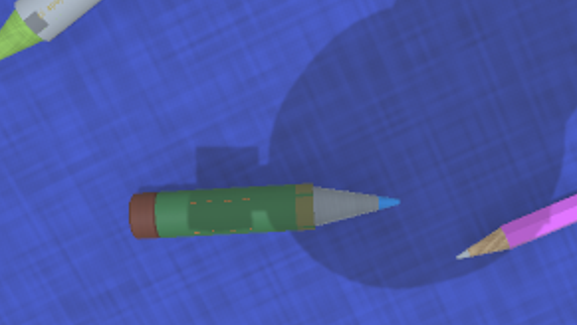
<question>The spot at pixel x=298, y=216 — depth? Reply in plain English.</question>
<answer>It's roughly 27.6 centimeters from the lens.</answer>
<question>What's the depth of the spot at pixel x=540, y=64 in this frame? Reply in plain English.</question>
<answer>Estimated at 27.9 centimeters.</answer>
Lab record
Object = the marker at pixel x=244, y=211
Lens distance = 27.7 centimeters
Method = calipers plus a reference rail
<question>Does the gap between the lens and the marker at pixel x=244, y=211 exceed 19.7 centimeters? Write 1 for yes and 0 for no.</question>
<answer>1</answer>
